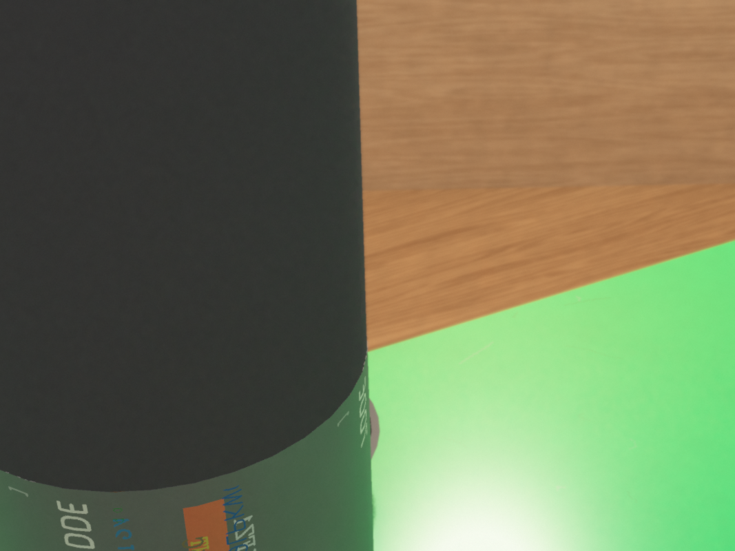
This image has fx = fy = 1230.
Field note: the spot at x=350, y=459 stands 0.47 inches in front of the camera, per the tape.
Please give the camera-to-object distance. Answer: That 0.47 inches doesn't fit this picture. I'd estimate 9.9 inches.
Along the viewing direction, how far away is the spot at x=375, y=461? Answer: That's 18.1 inches.
